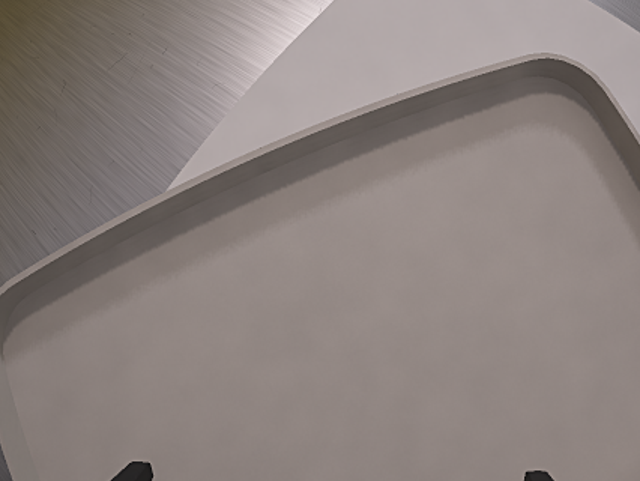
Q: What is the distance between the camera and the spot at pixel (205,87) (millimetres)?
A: 203
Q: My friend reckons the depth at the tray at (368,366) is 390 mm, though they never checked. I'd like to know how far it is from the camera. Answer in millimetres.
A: 157
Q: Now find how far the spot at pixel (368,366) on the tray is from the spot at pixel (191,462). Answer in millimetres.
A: 73
